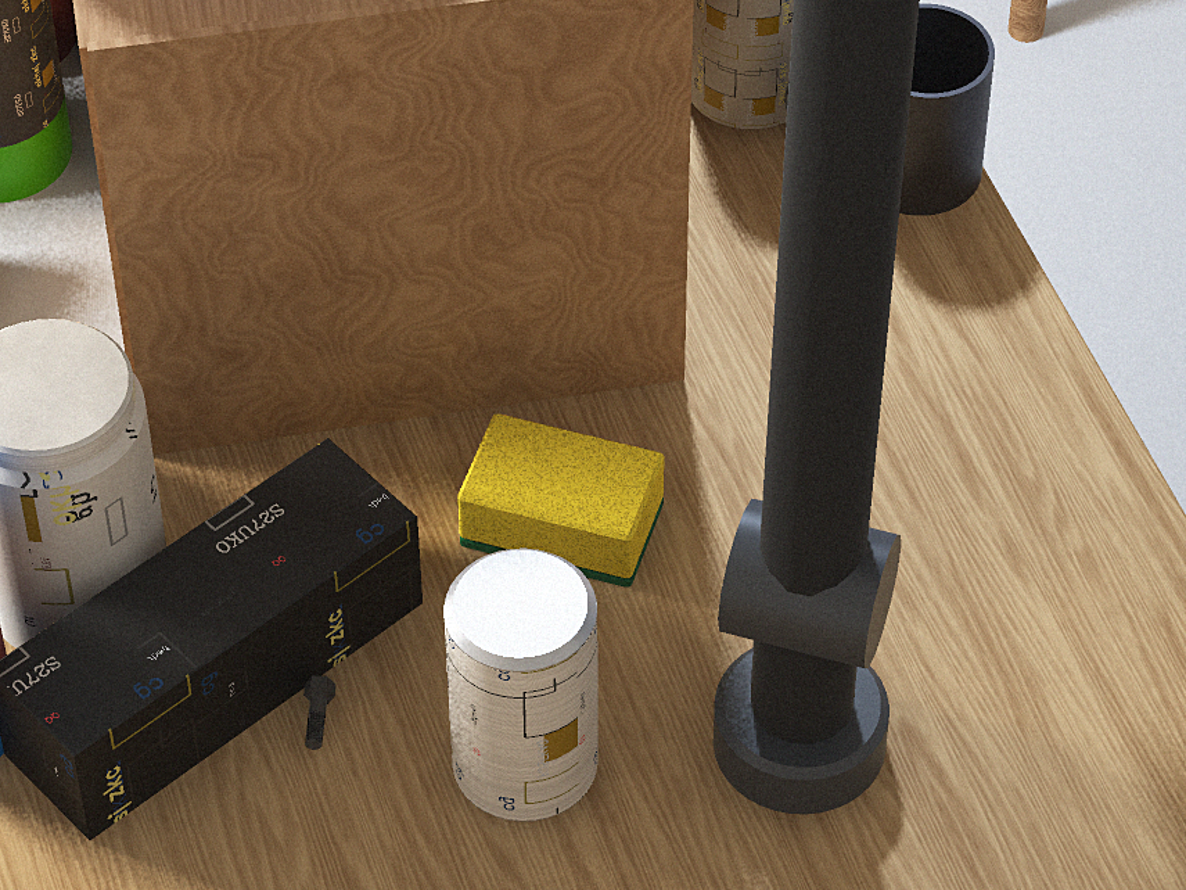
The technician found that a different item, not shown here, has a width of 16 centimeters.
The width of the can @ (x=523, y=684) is 6 centimeters.
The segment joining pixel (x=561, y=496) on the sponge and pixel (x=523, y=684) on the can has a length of 17 centimeters.
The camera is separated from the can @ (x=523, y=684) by 156 centimeters.
